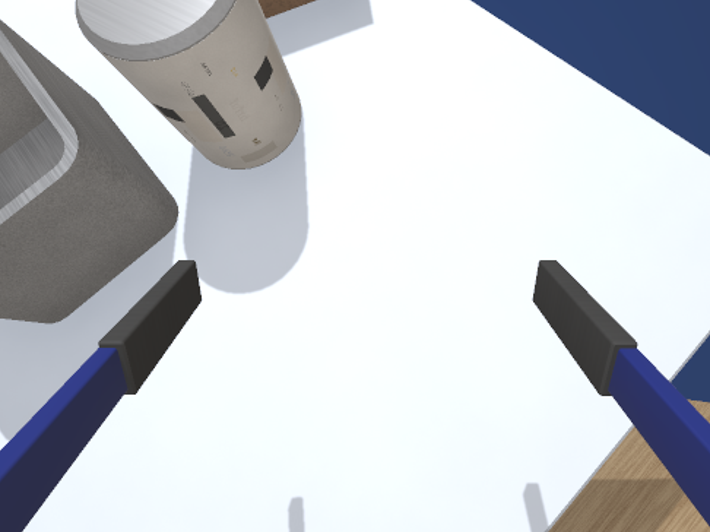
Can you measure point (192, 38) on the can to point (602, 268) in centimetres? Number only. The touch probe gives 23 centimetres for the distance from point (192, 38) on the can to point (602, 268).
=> 23
